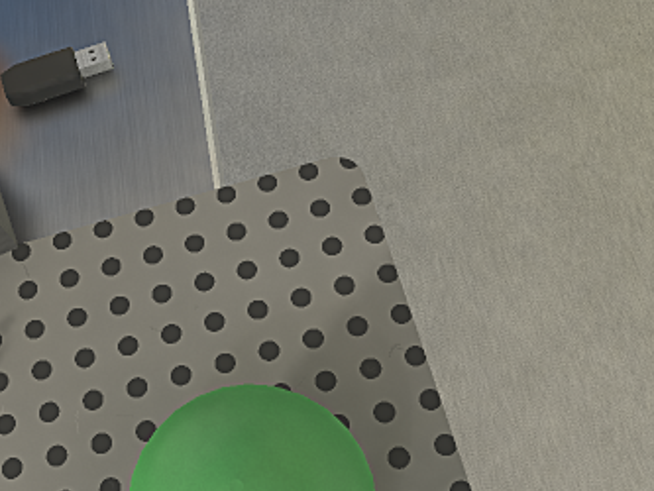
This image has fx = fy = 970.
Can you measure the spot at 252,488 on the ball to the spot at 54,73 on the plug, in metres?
Approximately 0.188 m.
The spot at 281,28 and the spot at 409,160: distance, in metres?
Approximately 0.268 m.
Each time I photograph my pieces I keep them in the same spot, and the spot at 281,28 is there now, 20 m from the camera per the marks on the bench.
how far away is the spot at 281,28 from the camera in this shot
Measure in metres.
I think there's been a mix-up: it looks like 1.339 m, not 20 m.
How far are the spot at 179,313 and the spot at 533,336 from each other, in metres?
Approximately 0.881 m.
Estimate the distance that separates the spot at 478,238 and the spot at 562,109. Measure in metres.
Approximately 0.212 m.
